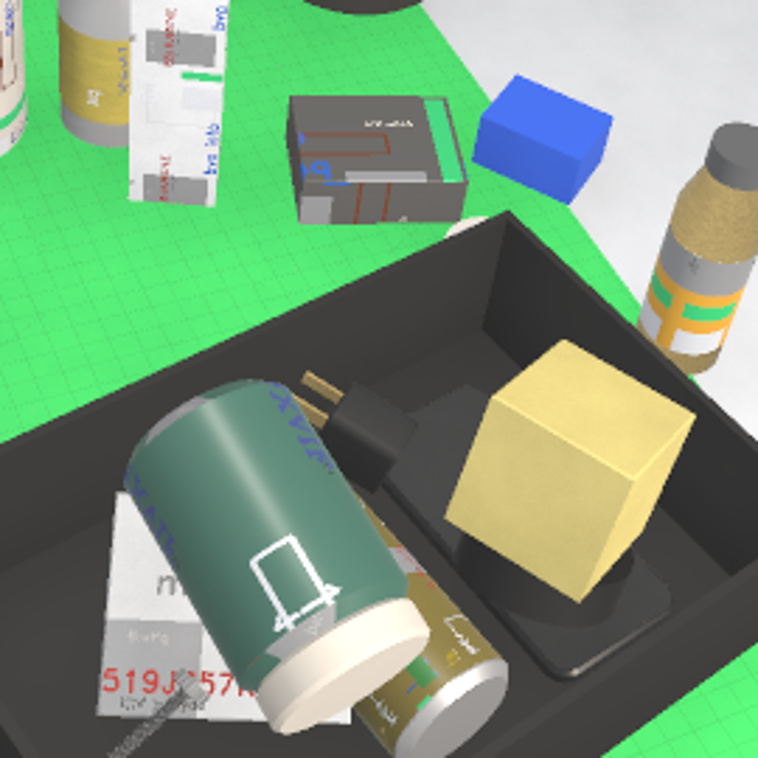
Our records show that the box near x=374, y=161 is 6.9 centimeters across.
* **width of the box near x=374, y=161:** 6.9 centimeters
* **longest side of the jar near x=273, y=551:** 9.3 centimeters
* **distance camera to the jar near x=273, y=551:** 43.9 centimeters
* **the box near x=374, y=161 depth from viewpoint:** 66.6 centimeters
